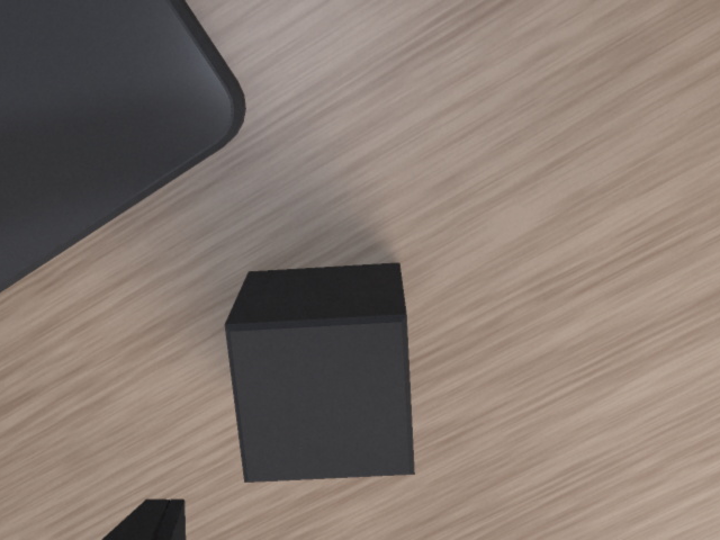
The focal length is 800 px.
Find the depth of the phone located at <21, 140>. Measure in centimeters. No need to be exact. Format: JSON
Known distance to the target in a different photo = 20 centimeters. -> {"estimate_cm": 16}
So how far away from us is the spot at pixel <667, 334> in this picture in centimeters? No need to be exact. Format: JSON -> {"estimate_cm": 19}
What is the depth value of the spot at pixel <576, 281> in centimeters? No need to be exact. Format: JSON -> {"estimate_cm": 18}
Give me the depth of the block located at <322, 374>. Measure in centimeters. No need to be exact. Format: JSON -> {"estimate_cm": 15}
